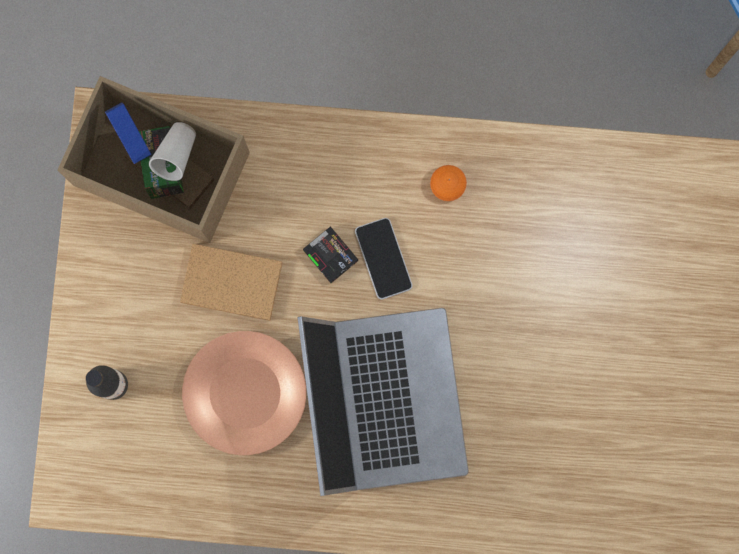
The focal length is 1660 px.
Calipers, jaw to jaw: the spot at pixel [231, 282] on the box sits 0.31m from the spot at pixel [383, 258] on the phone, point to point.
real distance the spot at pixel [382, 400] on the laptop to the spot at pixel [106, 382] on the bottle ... 0.55m.
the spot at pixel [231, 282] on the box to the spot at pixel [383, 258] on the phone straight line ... 0.31m.
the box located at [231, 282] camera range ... 3.33m.
